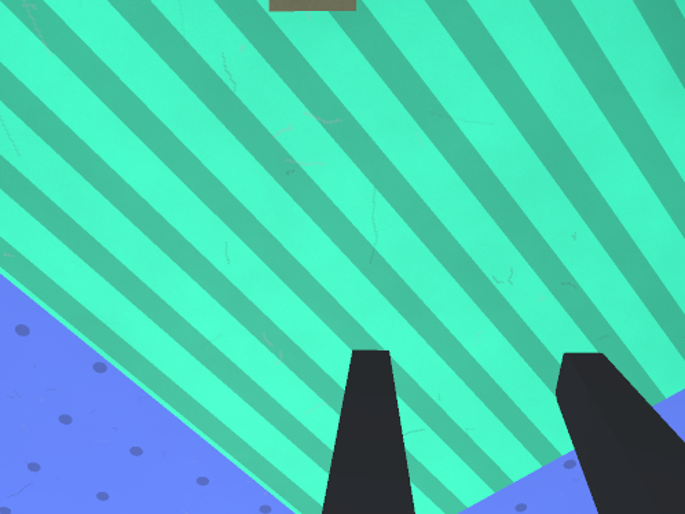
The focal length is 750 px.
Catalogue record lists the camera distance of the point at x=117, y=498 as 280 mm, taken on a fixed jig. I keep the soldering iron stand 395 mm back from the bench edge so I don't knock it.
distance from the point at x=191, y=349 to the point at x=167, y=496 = 72 mm
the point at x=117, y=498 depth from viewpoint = 280 mm
